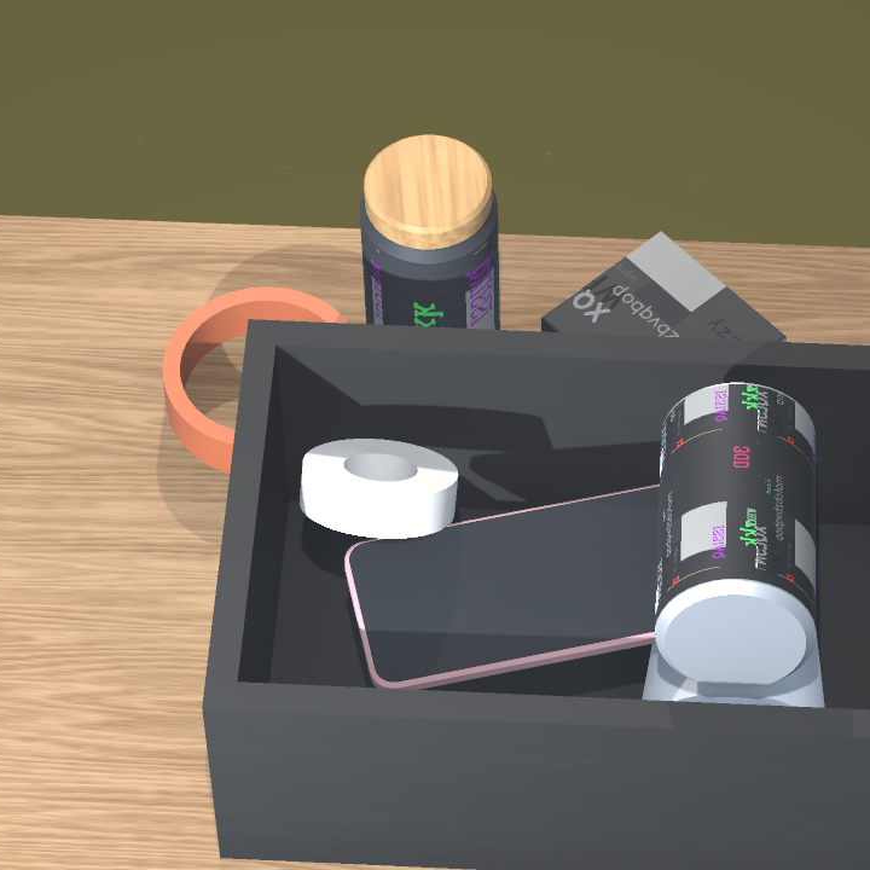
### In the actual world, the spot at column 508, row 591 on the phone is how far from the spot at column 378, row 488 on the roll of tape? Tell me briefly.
Looks like 0.07 m.

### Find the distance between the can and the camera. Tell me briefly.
Estimated at 1.82 m.

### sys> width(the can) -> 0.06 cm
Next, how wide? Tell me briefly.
About 0.06 m, going by the photo. Is 0.06 cm a typo?

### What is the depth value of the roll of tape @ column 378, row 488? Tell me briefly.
Approximately 1.88 m.

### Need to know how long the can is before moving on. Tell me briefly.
It's 0.13 m long.

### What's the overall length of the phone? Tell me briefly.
Approximately 0.13 m.

